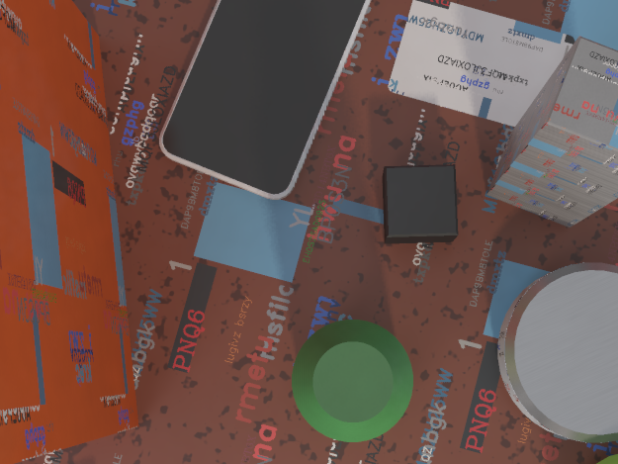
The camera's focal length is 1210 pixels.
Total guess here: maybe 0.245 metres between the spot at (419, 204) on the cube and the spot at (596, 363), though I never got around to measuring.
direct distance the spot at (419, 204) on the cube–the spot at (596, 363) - 0.112 metres
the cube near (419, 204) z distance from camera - 0.575 metres
